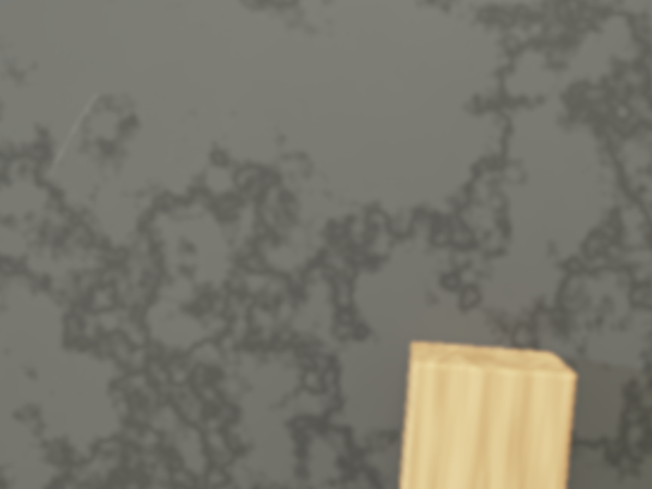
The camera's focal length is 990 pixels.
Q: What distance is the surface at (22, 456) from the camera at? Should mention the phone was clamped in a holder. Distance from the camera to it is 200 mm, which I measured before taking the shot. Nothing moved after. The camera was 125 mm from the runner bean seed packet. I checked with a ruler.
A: 200 mm
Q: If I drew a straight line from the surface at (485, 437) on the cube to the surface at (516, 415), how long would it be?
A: 6 mm
